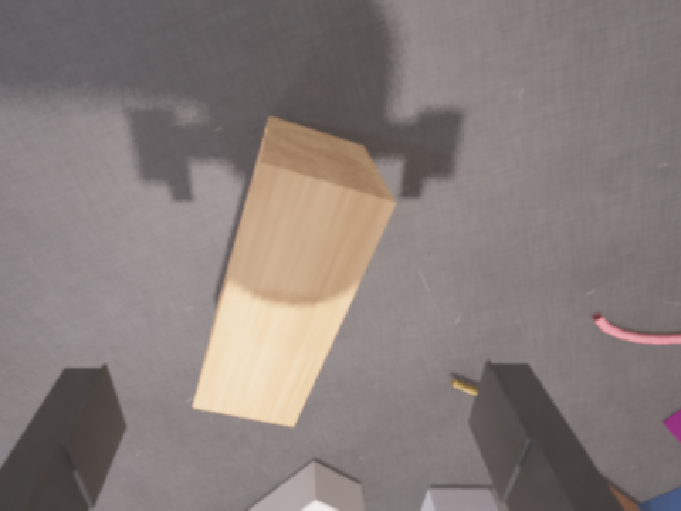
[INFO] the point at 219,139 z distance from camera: 182 mm
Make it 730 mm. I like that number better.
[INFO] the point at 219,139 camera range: 182 mm
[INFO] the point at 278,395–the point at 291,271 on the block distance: 60 mm
